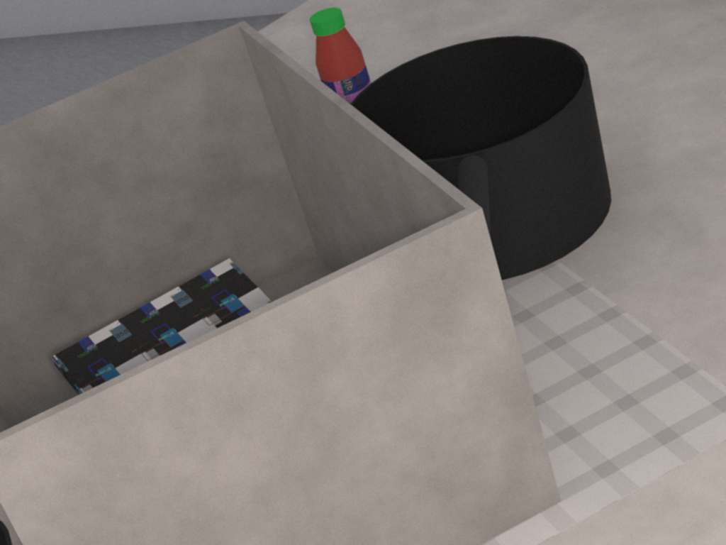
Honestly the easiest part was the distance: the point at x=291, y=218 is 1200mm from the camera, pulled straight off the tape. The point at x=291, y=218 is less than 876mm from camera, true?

No

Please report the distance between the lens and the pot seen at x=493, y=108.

1258mm

